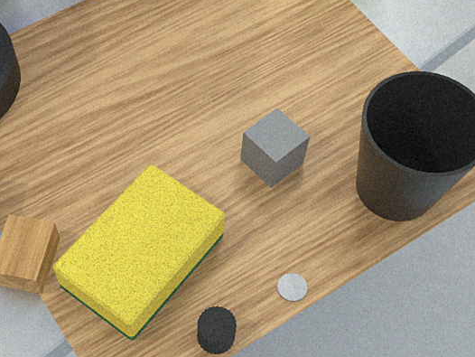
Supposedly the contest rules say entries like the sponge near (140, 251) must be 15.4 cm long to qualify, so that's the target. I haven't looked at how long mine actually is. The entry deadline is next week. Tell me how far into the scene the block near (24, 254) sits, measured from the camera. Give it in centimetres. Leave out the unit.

50.5

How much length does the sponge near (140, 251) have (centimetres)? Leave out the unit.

11.2

